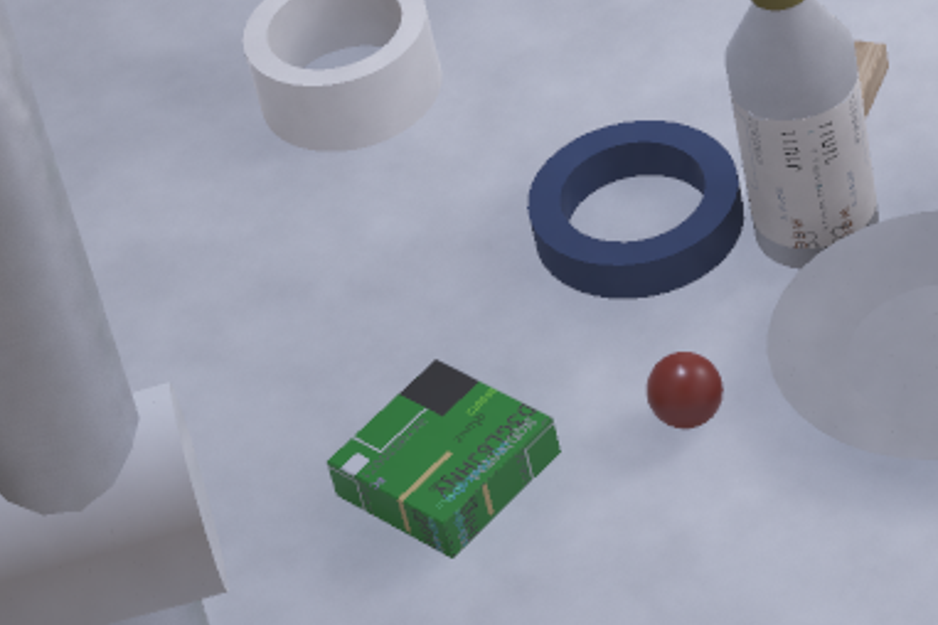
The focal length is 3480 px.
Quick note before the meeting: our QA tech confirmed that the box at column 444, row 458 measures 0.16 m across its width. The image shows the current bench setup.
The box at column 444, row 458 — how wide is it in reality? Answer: 0.16 m
